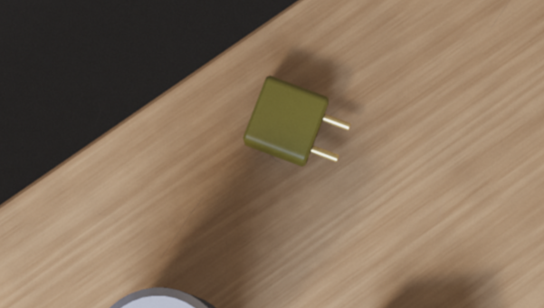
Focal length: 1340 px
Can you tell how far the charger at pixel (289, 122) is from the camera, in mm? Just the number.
731
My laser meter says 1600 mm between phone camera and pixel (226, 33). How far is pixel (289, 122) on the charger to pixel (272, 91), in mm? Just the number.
19
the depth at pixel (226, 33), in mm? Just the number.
1600
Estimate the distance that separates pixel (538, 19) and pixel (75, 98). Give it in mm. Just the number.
932
